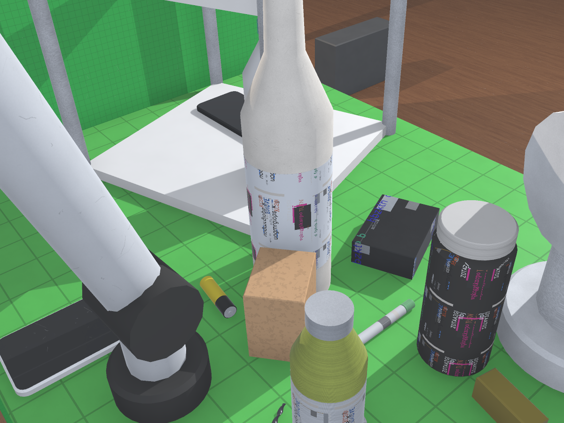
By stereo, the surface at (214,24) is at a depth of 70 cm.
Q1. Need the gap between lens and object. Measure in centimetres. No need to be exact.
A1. 70 cm

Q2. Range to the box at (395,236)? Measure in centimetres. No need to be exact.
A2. 47 cm

